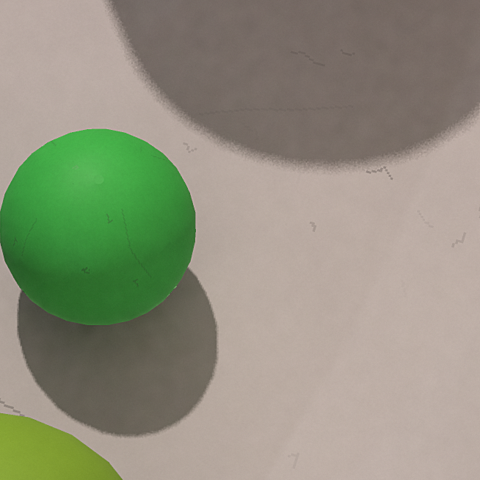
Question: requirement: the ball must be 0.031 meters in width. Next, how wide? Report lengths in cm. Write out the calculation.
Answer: Depth ≈ 85.6 cm
Endpoints: (0, 227), (195, 227)
Span in pixels = 195 − 0 = 195 px
Focal length ≈ 3970 px
Actual span = depth × span in pixels ÷ focal length = 85.6 × 195 ÷ 3970 = 4.2 cm
